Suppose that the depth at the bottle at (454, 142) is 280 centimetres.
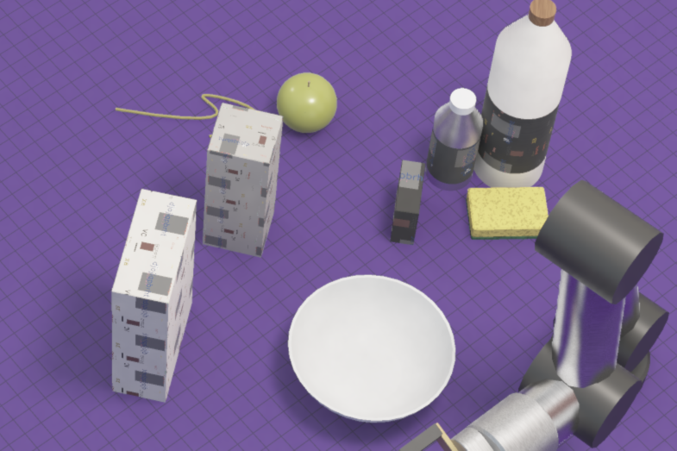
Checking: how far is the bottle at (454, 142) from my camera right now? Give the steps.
Depth = 280.0 cm (your figure)
There's nothing to calculate: the depth is 280.0 cm.
